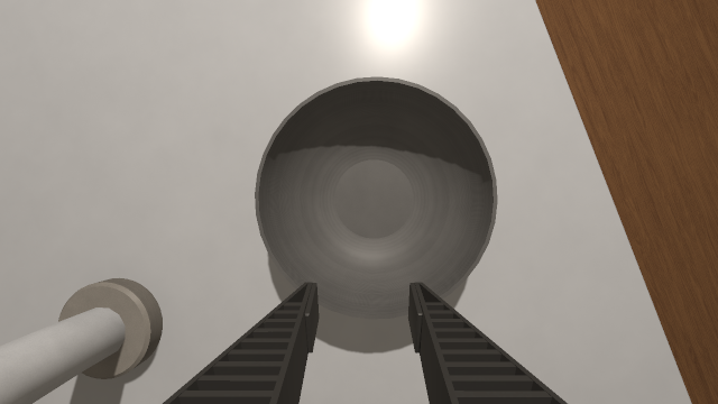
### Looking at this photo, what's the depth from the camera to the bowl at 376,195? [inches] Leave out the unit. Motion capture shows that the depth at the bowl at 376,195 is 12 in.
12

